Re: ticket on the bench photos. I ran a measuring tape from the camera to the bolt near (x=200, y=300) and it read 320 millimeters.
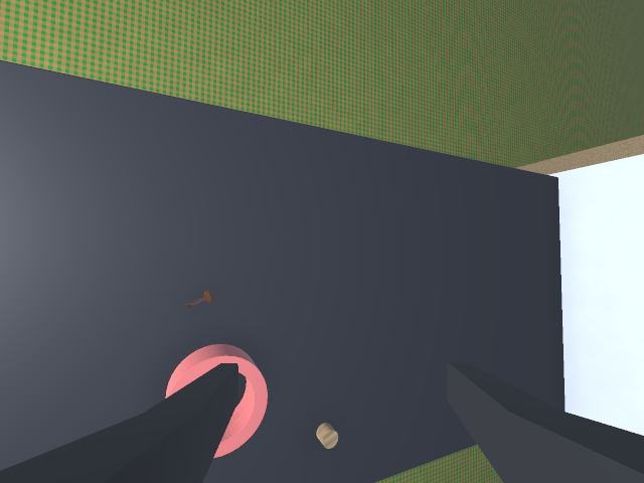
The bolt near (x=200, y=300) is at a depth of 320 millimeters.
